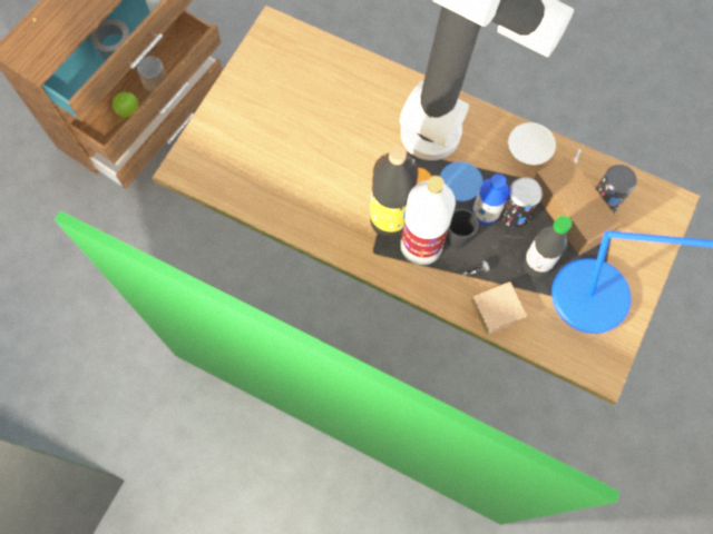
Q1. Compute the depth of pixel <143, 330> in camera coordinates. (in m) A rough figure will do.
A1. around 2.6 metres

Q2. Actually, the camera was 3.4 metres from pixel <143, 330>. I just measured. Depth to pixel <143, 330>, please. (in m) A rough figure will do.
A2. 3.4 metres

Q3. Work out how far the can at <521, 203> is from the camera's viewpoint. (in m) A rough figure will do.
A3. around 2.2 metres

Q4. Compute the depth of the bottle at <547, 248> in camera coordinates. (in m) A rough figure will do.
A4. around 2.1 metres

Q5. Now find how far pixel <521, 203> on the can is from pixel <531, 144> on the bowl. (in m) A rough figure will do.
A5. around 0.3 metres

